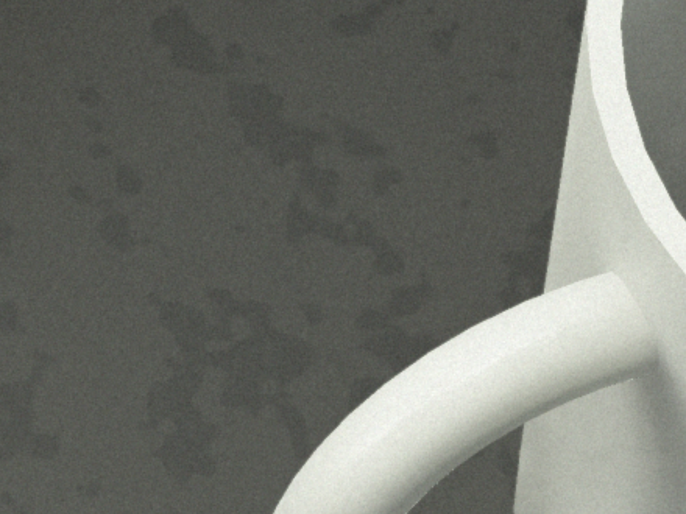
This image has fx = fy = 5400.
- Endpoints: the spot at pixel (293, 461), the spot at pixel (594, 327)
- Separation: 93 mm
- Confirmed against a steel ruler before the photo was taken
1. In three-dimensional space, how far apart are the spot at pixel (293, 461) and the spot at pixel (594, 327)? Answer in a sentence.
A straight line from the spot at pixel (293, 461) to the spot at pixel (594, 327) would be 93 mm long.
